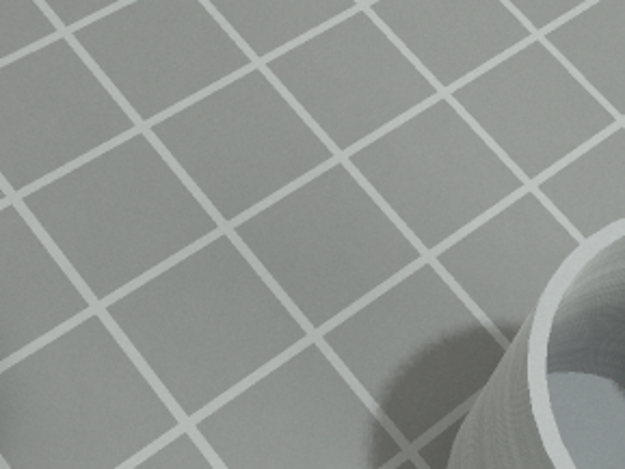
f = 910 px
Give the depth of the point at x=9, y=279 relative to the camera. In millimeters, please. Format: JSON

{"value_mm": 235}

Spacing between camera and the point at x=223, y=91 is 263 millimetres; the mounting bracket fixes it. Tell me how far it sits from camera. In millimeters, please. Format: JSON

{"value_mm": 263}

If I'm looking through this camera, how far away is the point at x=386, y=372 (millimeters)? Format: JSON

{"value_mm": 225}

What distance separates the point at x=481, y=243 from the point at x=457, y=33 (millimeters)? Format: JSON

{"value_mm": 70}

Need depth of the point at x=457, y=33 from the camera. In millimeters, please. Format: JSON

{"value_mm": 276}

